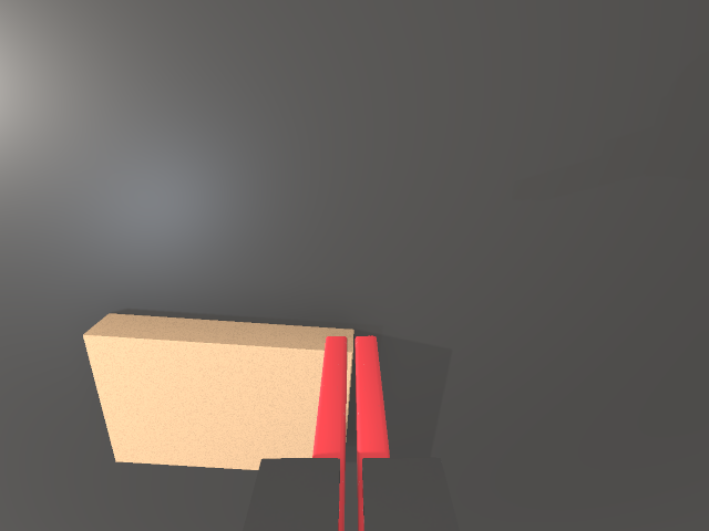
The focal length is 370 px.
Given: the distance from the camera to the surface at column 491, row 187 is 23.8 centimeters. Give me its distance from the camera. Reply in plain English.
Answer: The stated value is 23.8 centimeters.
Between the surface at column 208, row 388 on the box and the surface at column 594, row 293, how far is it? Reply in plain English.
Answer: 28.6 centimeters
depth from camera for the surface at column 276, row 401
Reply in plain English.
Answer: 27.1 centimeters from the camera.
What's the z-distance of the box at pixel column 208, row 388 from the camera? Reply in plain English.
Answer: Depth: 26.8 centimeters.
